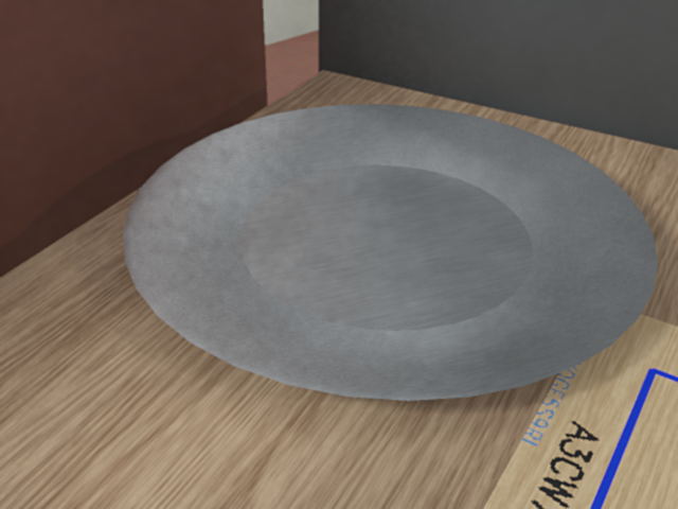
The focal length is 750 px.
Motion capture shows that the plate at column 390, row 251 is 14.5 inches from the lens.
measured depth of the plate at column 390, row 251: 14.5 inches
